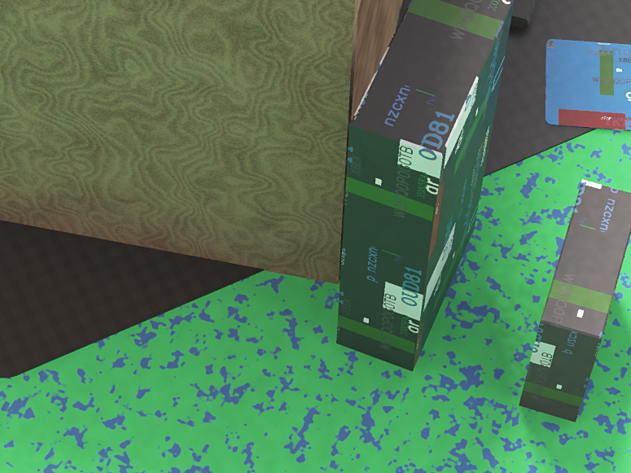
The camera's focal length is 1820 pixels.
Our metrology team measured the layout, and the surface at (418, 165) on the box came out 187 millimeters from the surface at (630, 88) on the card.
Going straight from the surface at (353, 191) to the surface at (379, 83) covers 36 millimeters.
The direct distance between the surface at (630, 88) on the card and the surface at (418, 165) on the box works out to 187 millimeters.
